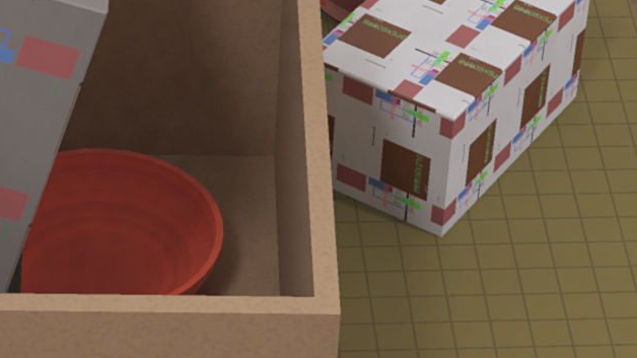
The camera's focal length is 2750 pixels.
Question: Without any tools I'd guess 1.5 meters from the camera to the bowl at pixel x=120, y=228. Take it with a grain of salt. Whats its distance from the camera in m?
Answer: 1.23

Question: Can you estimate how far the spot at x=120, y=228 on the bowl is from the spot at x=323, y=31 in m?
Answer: 0.19

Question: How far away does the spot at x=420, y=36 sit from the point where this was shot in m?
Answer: 1.25

